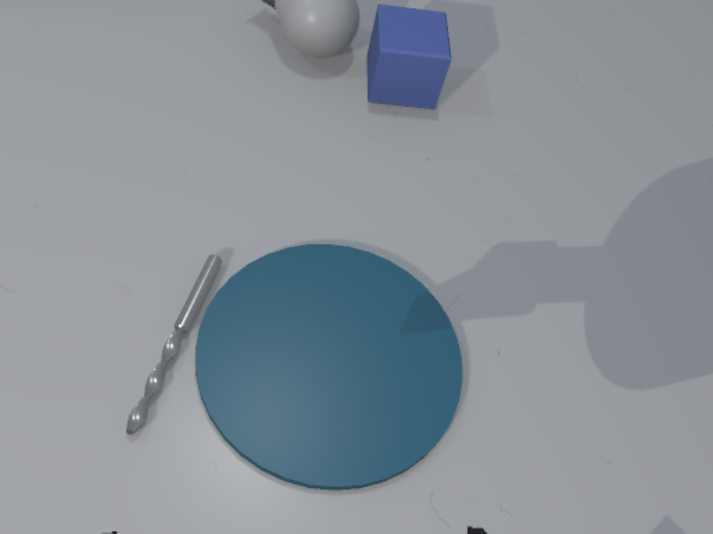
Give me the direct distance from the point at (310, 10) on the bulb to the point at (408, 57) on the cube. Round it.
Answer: 2in or so.
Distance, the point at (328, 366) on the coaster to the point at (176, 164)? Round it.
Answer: Roughly 5in.
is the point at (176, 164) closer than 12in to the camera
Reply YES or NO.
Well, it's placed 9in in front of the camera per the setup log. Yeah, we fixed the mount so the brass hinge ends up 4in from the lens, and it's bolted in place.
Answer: YES.
